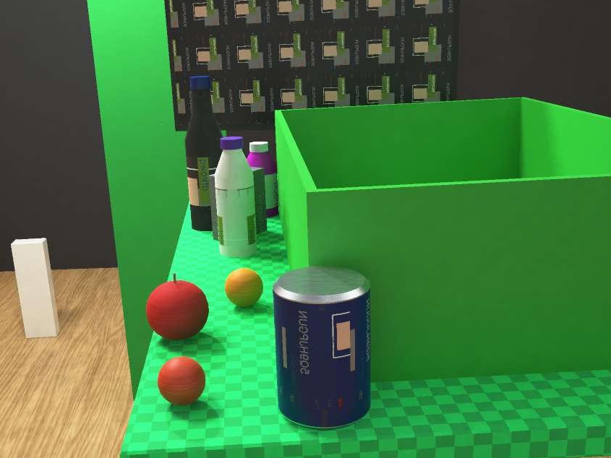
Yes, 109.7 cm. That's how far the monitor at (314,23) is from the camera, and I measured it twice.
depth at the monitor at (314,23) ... 109.7 cm
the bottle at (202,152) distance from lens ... 95.1 cm
